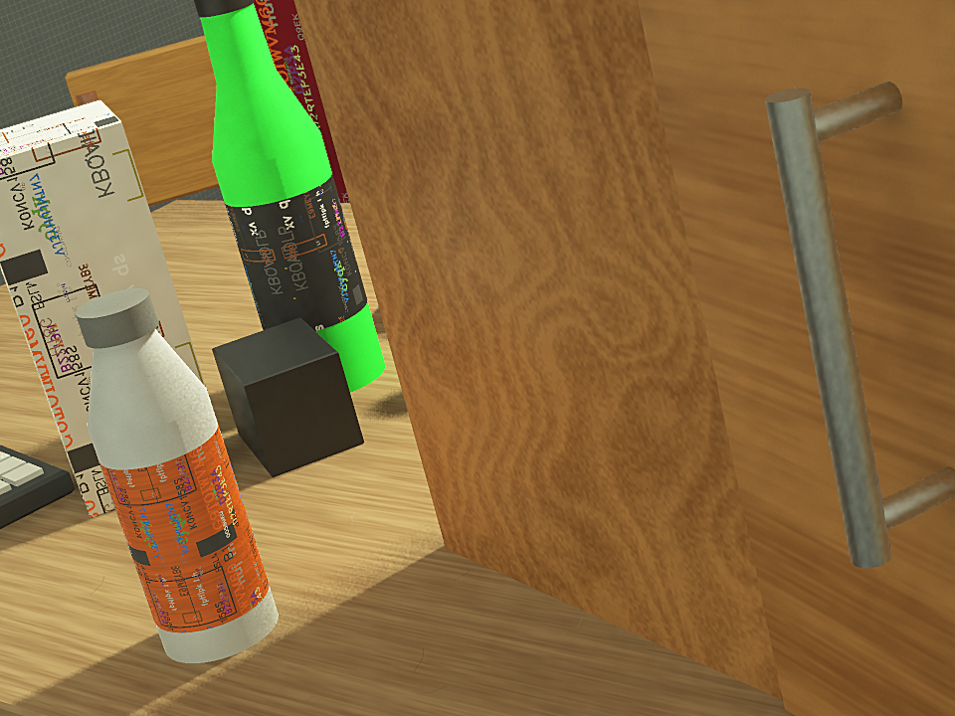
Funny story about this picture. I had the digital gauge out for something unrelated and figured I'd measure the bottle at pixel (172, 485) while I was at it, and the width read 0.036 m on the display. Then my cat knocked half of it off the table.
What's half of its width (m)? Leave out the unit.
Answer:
0.018
